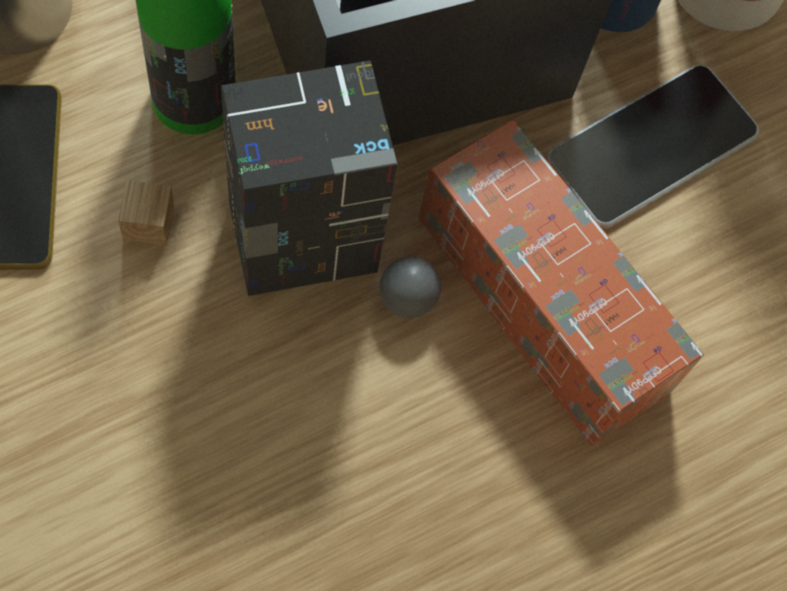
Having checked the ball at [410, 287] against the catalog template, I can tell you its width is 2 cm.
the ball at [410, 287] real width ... 2 cm.
